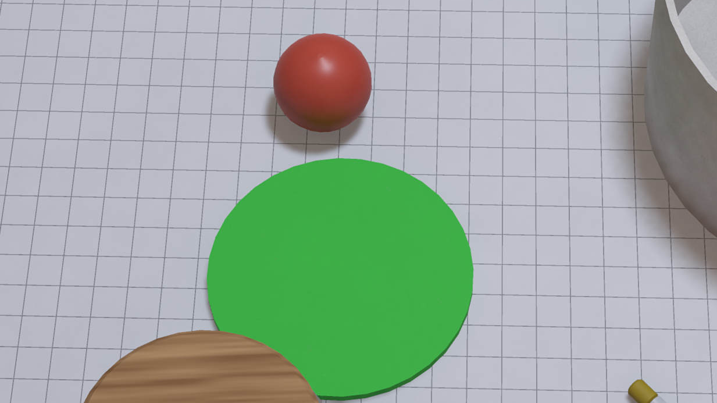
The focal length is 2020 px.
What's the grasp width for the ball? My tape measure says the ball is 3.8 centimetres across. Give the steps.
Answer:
Physical size = 3.8 cm (given)
So the width is 3.8 cm.
